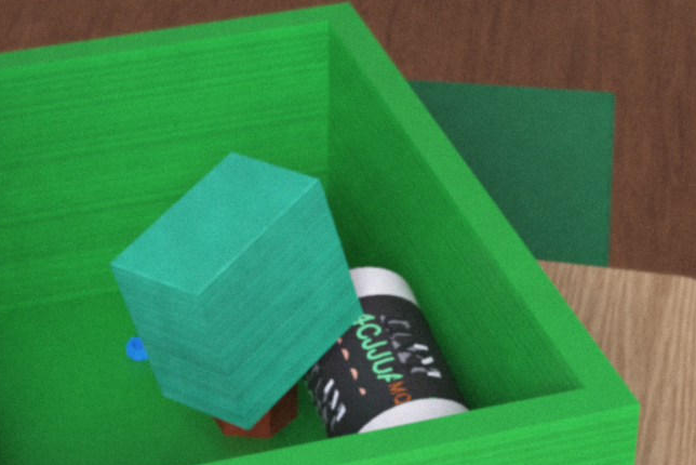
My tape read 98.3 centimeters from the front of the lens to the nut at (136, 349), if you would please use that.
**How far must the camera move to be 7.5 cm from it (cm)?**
It works out to 90.8 cm.

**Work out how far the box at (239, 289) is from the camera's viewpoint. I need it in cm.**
The camera is 80.7 cm from the box at (239, 289).

